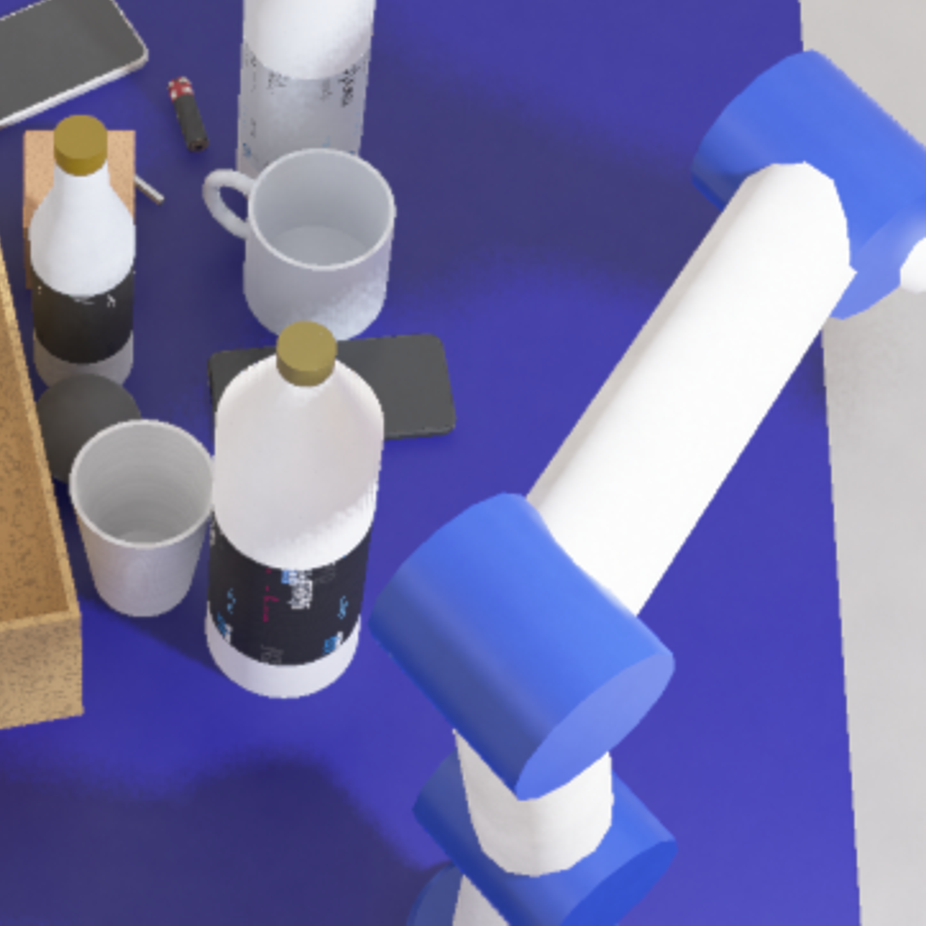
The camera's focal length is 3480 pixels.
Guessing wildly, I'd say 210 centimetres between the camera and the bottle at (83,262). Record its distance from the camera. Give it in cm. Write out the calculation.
True span ≈ 5.7 cm
Edges: (31, 250), (131, 250)
Apparent span = 131 - 31 = 100 px
Distance = focal length * true span / apparent span = 3480 * 5.7 / 100 = 198.4 cm
